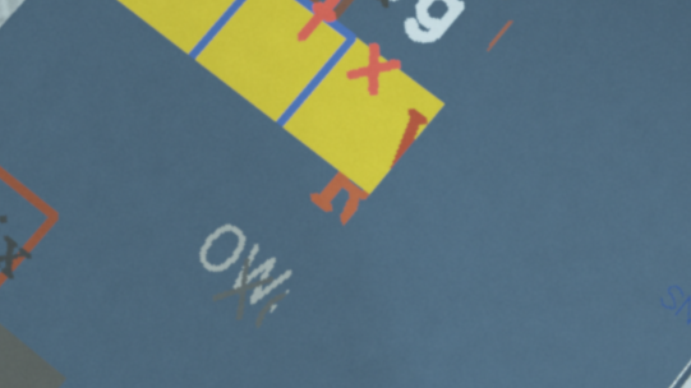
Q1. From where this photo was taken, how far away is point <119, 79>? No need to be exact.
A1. Roughly 0.42 m.

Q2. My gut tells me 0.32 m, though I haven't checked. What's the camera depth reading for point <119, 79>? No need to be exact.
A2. Roughly 0.42 m.

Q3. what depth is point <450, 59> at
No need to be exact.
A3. Roughly 0.42 m.

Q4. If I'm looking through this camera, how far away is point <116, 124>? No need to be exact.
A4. Roughly 0.42 m.

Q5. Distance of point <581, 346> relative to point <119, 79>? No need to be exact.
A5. Roughly 0.11 m.

